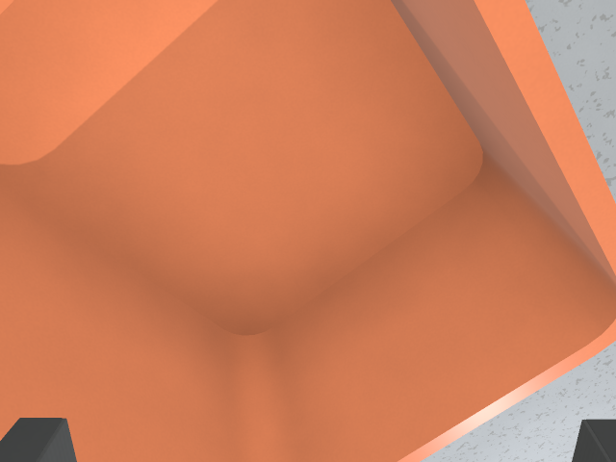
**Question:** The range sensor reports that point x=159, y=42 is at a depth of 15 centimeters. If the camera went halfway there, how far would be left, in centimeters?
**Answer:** That comes to 7.5 centimeters.

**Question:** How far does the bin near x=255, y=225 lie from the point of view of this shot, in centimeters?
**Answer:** The bin near x=255, y=225 has a depth from the camera of 19.2 centimeters.

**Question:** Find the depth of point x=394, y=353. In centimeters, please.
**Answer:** The distance between the lens and point x=394, y=353 is 17.7 centimeters.

